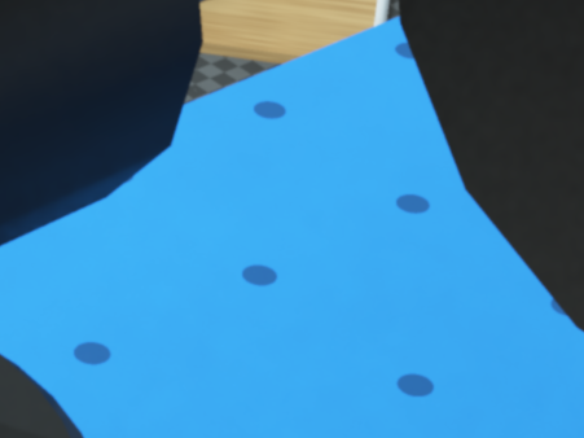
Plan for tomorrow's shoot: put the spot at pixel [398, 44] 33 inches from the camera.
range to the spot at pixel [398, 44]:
27.8 inches.
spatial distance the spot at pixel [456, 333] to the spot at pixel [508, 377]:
0.7 inches.
